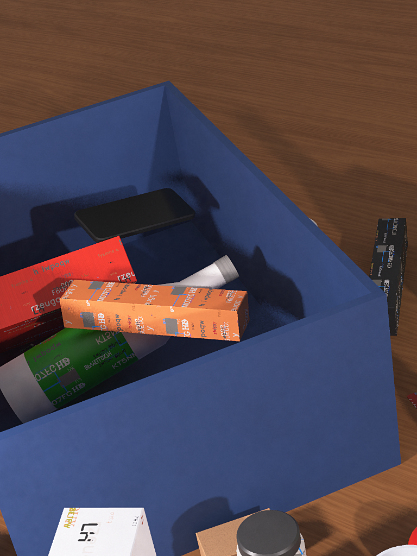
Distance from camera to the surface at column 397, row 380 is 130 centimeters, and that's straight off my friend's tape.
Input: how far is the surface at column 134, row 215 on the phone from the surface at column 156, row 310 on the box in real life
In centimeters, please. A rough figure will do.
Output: 22
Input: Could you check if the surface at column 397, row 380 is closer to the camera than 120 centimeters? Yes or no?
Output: No
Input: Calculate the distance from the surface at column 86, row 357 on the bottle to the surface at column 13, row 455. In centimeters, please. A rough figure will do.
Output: 30
